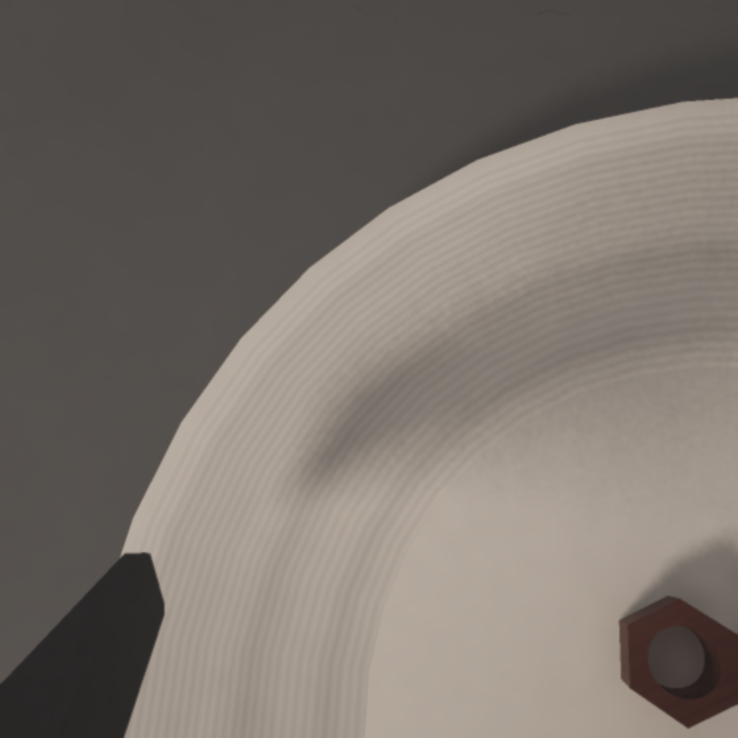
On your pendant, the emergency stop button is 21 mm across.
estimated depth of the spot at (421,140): 176 mm
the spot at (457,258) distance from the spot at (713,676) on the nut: 98 mm
